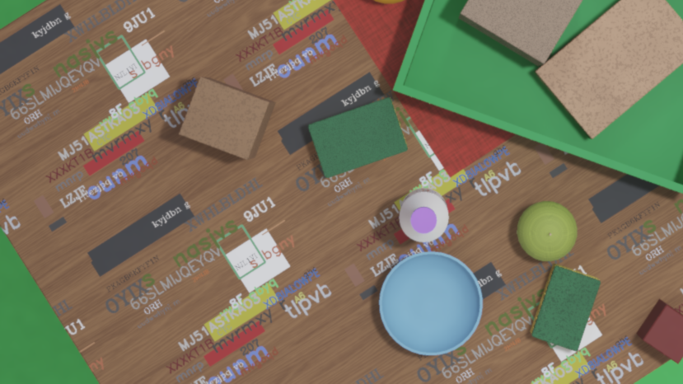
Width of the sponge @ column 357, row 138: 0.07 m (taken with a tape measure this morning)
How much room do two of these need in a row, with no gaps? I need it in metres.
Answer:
0.14 m
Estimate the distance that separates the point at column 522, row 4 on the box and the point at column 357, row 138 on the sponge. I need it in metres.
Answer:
0.26 m
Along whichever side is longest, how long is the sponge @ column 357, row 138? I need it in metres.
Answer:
0.11 m
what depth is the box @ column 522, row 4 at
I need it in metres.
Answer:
1.61 m
